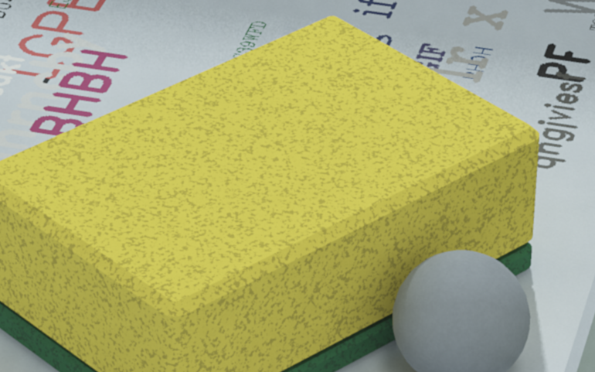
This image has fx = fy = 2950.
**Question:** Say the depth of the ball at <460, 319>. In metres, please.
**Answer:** 0.557m

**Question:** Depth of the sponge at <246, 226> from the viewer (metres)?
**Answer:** 0.559m

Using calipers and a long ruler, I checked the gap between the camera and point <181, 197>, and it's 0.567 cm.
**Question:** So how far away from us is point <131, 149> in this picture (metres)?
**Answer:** 0.581m

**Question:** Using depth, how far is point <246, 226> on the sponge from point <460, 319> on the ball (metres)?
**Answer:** 0.044m

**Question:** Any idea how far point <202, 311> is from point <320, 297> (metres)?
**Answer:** 0.031m

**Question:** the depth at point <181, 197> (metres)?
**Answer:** That 0.567 cm doesn't fit this picture. I'd estimate 0.567m.

